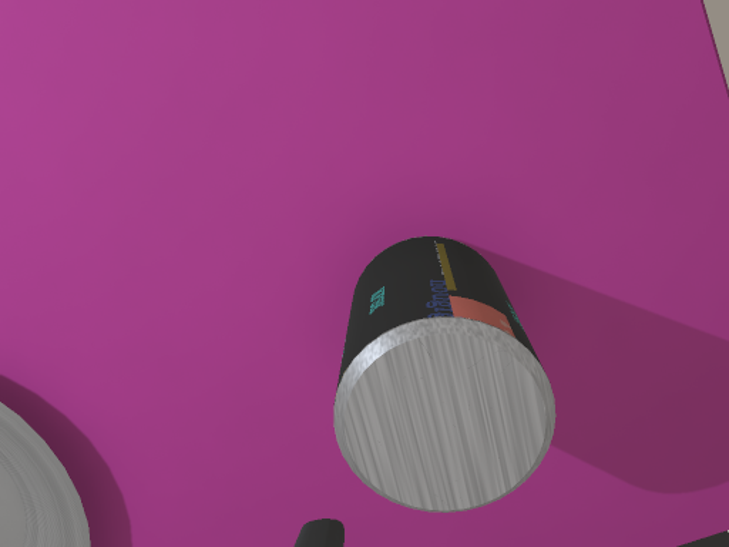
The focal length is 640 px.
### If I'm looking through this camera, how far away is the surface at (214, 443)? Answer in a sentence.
It's about 0.343 m away.

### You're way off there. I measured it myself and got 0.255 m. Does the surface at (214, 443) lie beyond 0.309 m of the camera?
no

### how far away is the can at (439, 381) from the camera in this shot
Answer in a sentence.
The depth is 0.151 m.

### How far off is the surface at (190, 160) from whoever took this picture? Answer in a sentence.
The camera is 0.22 m from the surface at (190, 160).

